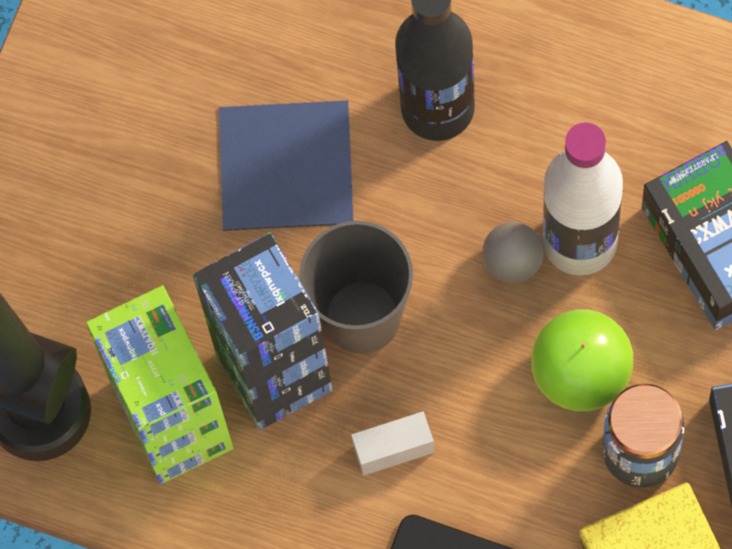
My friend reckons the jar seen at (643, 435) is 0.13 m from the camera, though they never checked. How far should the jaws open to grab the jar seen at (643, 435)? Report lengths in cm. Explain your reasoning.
Depth ≈ 264.0 cm
Opposite edges: (604, 429), (682, 441)
Apparent size = √((682 − 604)² + (441 − 429)²) = 79 px
Focal length ≈ 3490 px
Real size = depth × apparent size / focal length = 264.0 × 79 / 3490 = 6.0 cm
